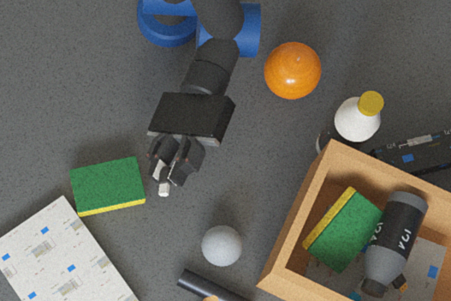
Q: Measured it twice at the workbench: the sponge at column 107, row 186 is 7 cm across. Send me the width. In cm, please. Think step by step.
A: Actual size = 7.0 cm (given)
There's nothing to calculate: the width is 7.0 cm.
